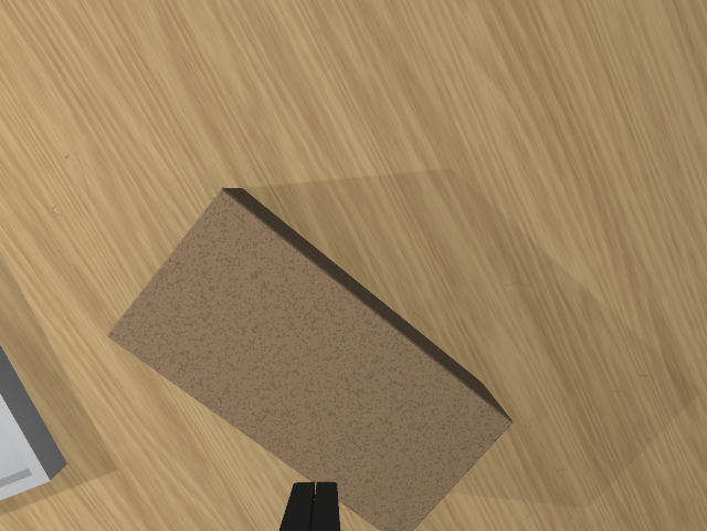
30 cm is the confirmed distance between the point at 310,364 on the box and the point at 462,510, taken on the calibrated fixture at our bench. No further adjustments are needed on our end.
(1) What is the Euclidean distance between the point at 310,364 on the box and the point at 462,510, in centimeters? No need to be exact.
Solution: 30 cm
